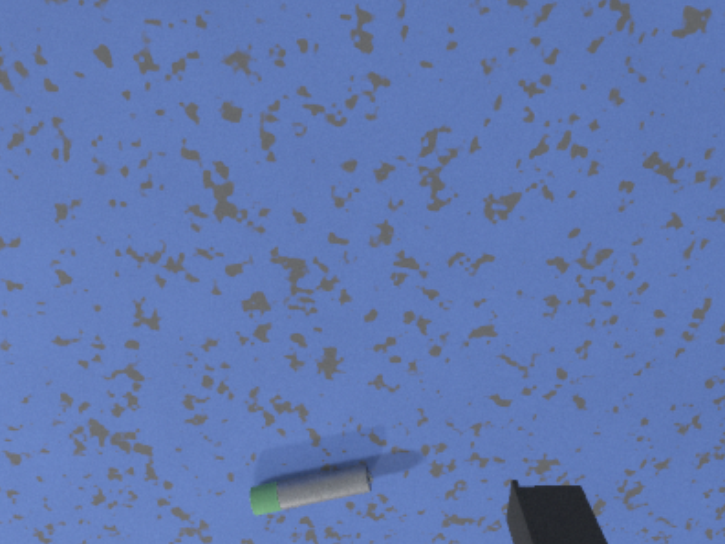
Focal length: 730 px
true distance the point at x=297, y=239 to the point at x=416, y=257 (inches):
1.5
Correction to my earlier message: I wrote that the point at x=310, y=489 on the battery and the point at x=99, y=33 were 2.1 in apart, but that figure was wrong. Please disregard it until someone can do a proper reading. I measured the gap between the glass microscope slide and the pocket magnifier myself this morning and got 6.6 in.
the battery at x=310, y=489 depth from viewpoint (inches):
10.3
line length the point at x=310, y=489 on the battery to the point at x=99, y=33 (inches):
6.5
